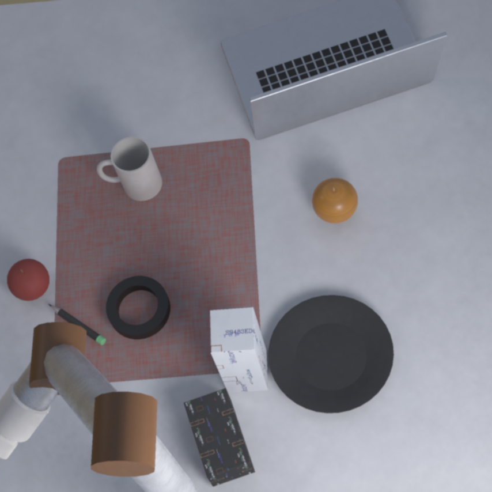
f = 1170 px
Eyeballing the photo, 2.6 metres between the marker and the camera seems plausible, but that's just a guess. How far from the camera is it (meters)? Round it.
2.1 metres
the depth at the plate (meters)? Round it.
2 metres
